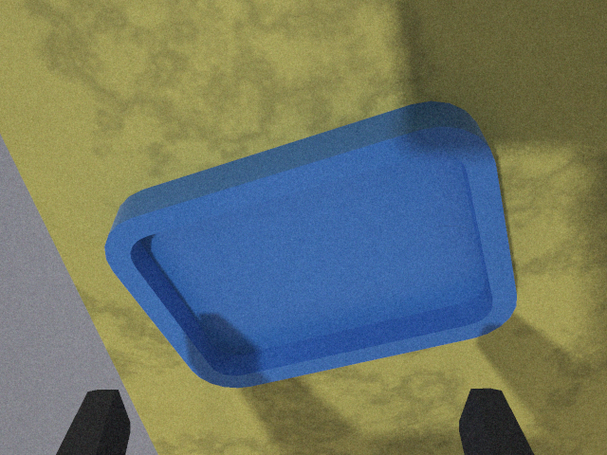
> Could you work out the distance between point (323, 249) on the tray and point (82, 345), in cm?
8.7
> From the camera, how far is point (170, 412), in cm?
19.4
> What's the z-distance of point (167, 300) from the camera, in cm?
14.5
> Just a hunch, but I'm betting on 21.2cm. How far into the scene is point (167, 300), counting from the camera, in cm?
14.5
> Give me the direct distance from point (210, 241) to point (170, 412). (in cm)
8.6
